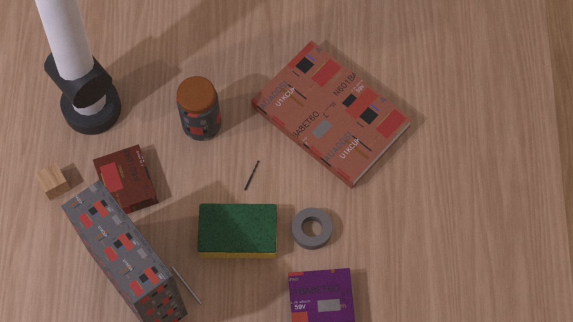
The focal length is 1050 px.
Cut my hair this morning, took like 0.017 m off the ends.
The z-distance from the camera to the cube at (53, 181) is 1.57 m.
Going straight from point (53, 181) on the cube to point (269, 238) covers 0.34 m.
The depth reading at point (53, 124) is 1.64 m.
